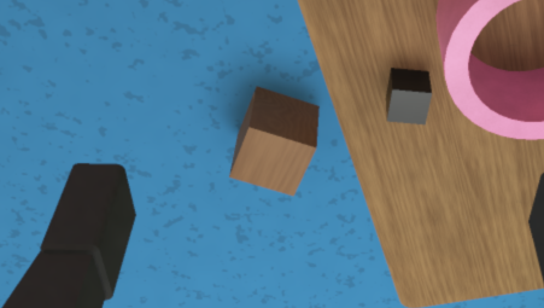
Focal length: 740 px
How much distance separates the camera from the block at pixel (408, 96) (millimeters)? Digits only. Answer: 405
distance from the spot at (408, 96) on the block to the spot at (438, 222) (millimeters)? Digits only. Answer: 127
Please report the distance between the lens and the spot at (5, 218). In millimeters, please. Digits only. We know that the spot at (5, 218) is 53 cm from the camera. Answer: 530
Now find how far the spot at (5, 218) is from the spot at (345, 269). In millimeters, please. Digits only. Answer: 241
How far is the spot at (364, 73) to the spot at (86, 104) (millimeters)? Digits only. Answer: 171
